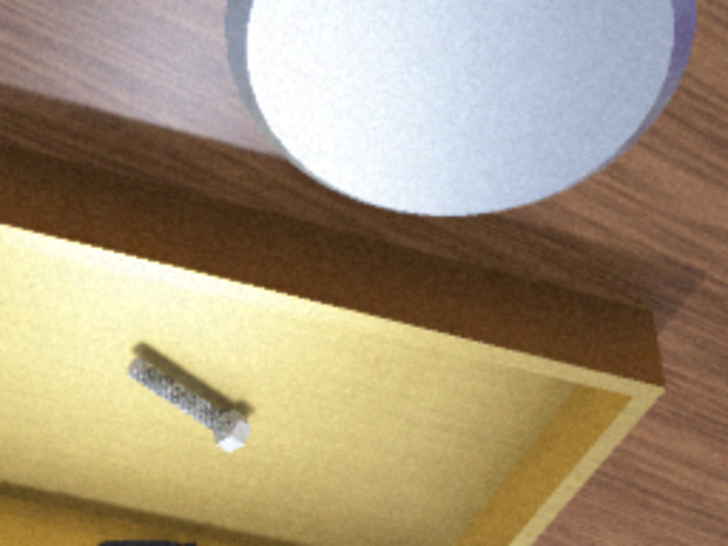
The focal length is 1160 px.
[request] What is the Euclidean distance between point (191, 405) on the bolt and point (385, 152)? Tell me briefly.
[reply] Around 234 mm.
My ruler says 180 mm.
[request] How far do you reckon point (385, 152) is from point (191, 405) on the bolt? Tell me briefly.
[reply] From what you told me, 180 mm.
